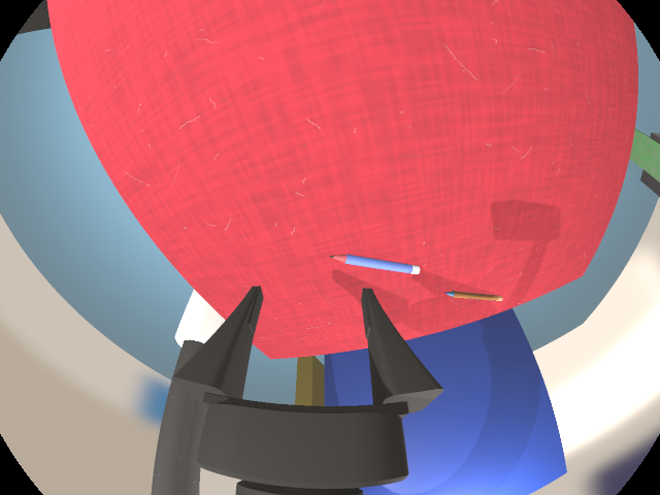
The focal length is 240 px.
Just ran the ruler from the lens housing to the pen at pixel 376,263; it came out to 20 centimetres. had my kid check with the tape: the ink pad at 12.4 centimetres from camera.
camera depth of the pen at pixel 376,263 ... 20 centimetres.
